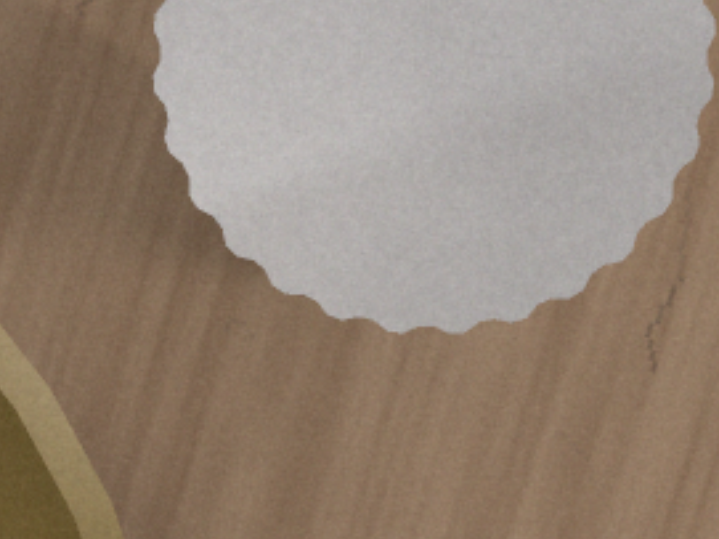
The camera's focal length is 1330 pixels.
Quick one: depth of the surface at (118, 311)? 12.6 cm
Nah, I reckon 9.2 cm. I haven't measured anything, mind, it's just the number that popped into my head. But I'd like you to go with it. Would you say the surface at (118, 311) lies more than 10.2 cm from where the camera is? yes
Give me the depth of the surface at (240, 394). 12.7 cm
